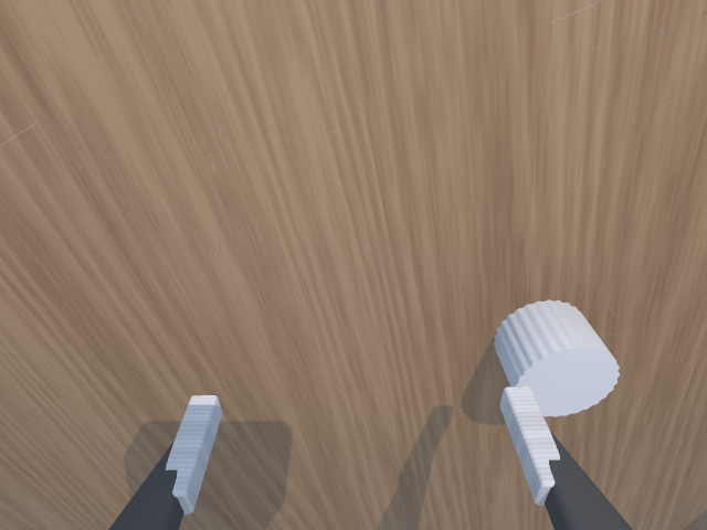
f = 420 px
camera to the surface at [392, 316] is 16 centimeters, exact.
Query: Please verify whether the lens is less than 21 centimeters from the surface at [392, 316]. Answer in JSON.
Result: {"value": true}
